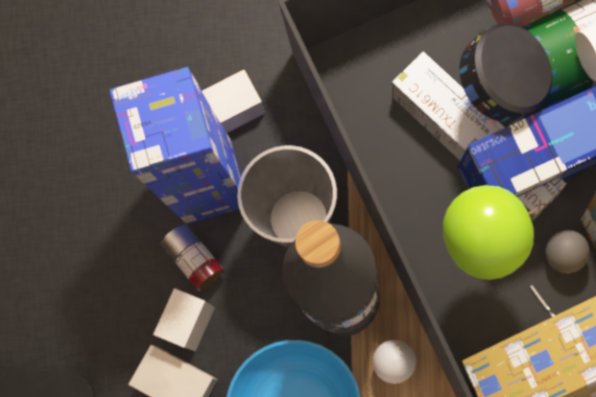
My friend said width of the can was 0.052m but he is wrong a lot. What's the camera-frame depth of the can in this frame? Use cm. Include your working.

True size ≈ 8.8 cm
Opposite edges: (468, 98), (543, 47)
Size in pixels = √((543 − 468)² + (98 − 47)²) = 91 px
Focal length ≈ 890 px
Distance from the camera = focal length × true size / size in pixels = 890 × 8.8 / 91 = 86.1 cm
